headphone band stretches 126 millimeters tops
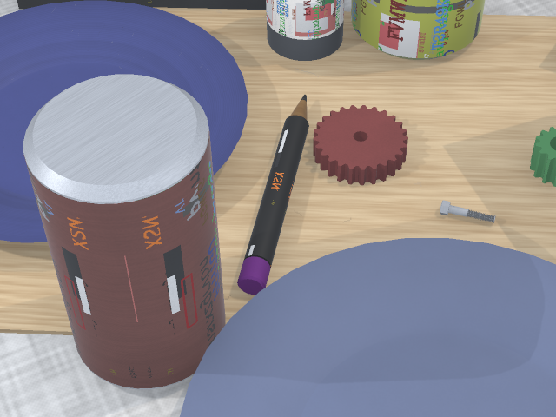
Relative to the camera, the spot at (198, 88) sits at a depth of 547 millimeters.
